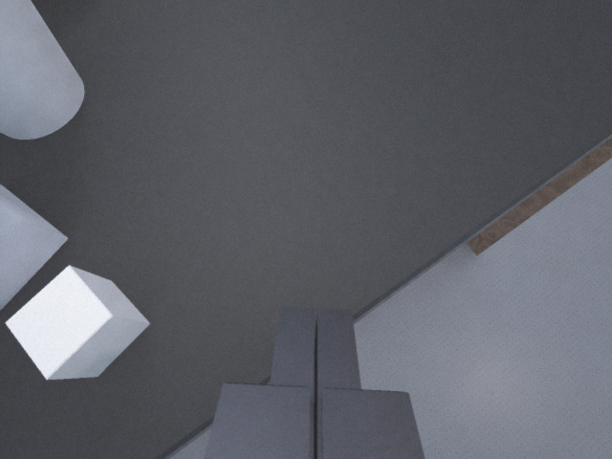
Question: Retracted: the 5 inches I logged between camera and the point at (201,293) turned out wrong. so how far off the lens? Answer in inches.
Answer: Approximately 6.1 inches.

